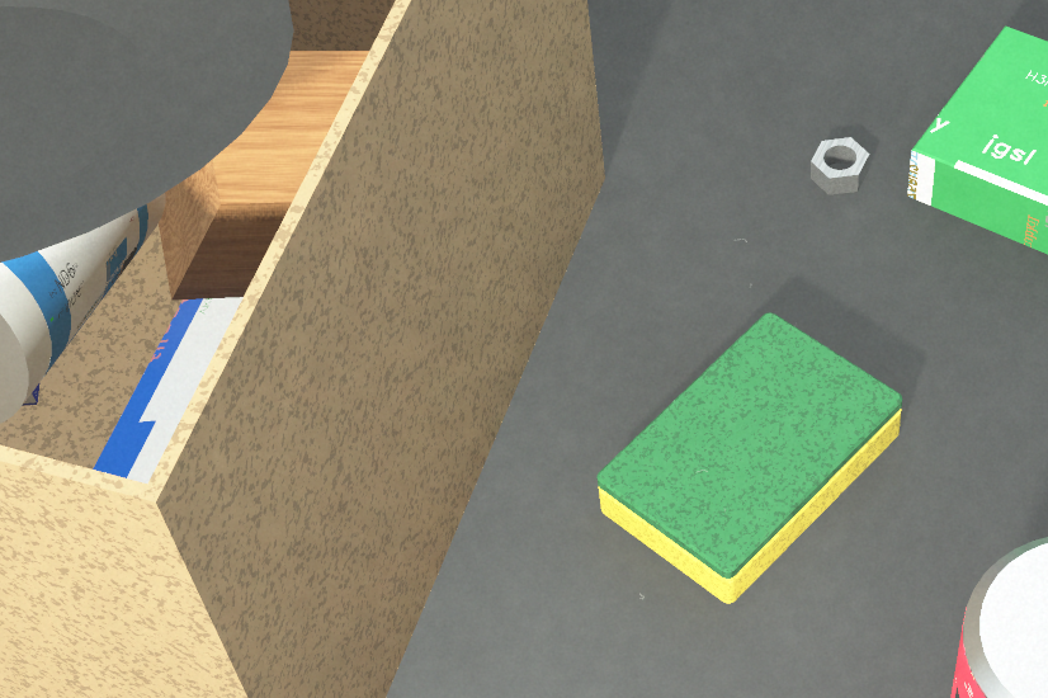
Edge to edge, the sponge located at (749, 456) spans 2.5 inches.
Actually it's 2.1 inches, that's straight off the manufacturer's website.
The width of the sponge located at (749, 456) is 2.1 inches.
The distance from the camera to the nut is 26 inches.
